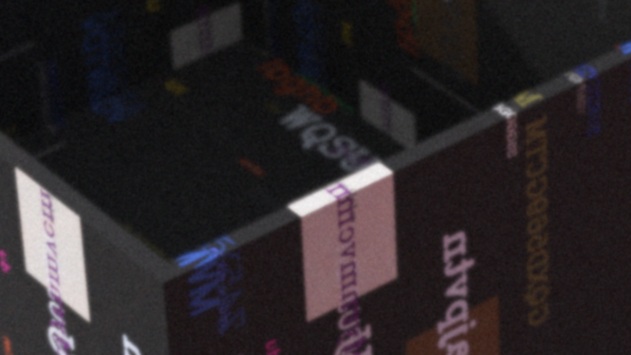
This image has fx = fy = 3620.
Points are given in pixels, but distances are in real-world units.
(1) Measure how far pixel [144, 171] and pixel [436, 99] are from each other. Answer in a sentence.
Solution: In the real scene, pixel [144, 171] and pixel [436, 99] are separated by 46 millimetres, point to point.
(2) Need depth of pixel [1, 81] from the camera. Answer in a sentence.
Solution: Relative to the camera, pixel [1, 81] sits at a depth of 550 millimetres.
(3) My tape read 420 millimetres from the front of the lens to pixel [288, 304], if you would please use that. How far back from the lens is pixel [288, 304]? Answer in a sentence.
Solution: In camera coordinates, pixel [288, 304] has a depth of 420 millimetres.
